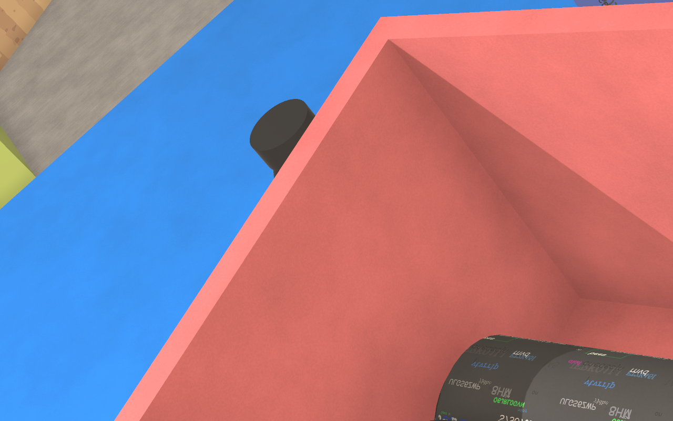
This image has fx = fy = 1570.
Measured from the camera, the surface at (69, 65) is 132.6 inches away.
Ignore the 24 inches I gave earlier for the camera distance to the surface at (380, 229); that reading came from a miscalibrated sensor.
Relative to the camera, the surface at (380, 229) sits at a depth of 24.3 inches.
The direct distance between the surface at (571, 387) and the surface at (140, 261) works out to 16.4 inches.
